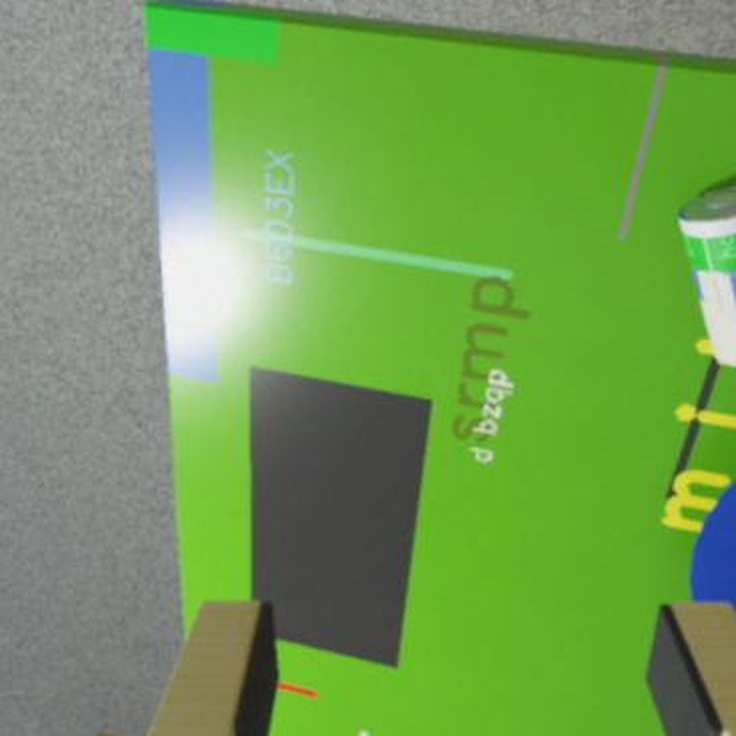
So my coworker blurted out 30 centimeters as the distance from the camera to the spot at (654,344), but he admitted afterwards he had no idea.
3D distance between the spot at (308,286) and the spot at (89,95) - 117 centimeters.
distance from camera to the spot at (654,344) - 24 centimeters.
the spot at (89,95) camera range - 123 centimeters.
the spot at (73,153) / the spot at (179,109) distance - 120 centimeters.
